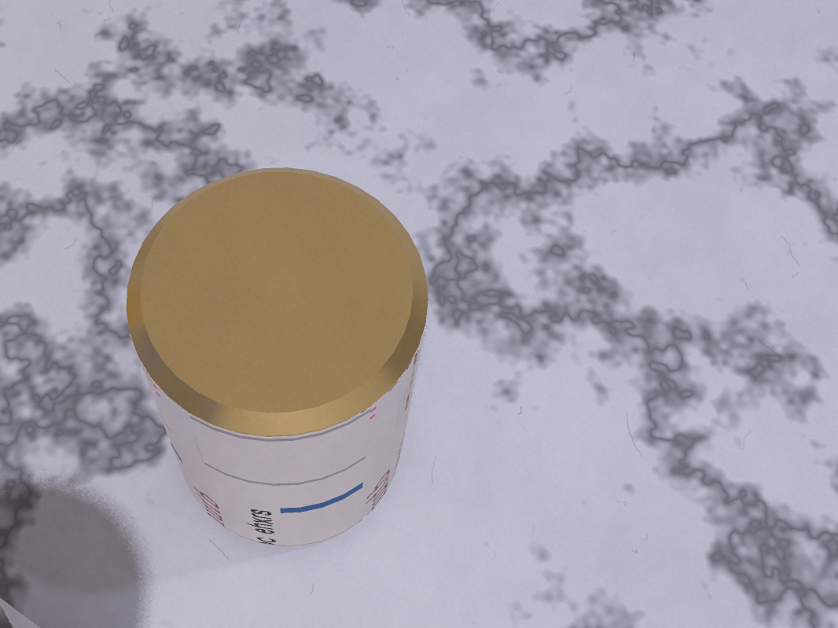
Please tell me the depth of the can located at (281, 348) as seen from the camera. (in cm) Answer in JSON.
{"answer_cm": 25}

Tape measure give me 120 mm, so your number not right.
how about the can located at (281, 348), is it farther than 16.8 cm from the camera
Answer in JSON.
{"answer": false}

